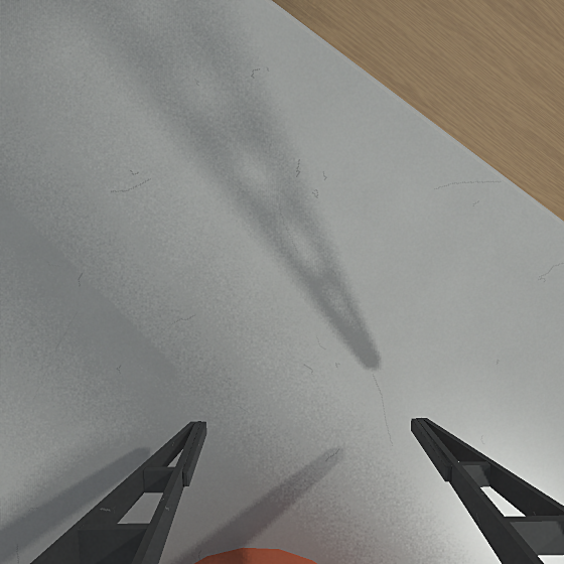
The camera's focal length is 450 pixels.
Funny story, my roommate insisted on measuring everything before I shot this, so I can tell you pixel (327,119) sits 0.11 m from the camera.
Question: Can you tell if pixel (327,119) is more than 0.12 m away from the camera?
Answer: No.

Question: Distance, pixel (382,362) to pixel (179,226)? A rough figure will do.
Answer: 0.06 m.

